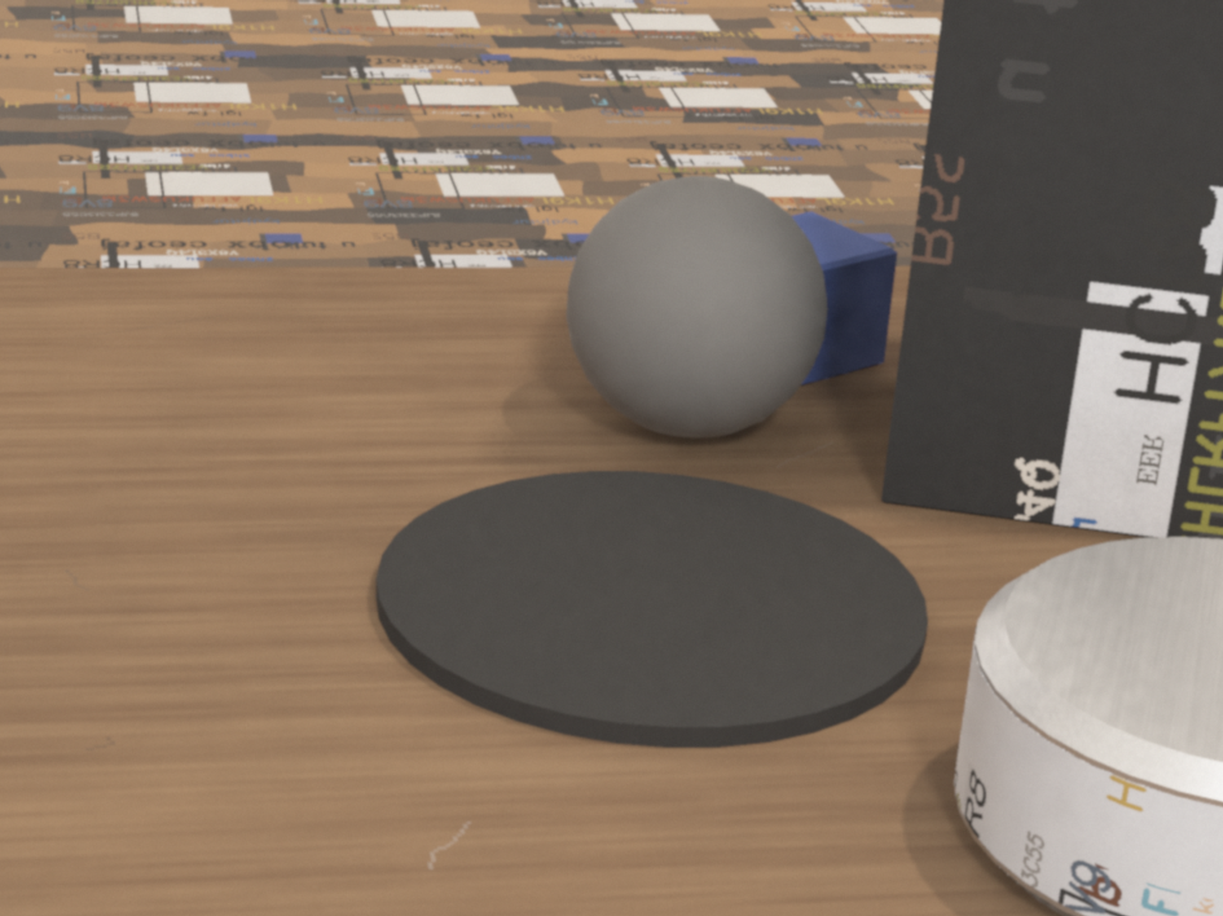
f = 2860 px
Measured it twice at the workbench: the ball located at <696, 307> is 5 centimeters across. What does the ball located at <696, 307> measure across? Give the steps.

Real span: about 5.0 cm (as stated)
So the width is 5.0 cm.
